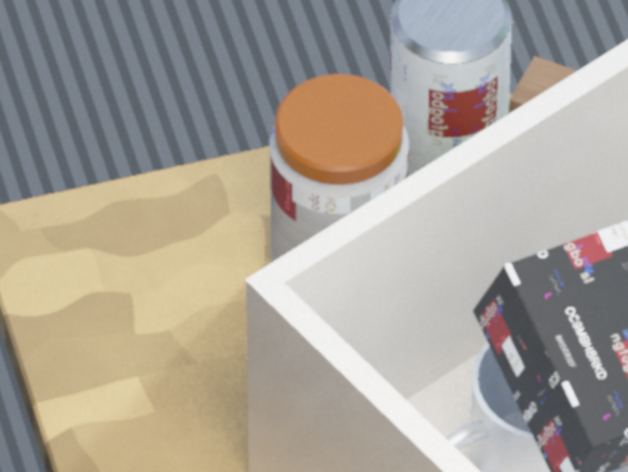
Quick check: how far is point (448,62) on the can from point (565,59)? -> 1.08 m
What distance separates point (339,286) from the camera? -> 3.13 m
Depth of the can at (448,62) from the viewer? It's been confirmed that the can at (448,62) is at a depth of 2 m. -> 2 m
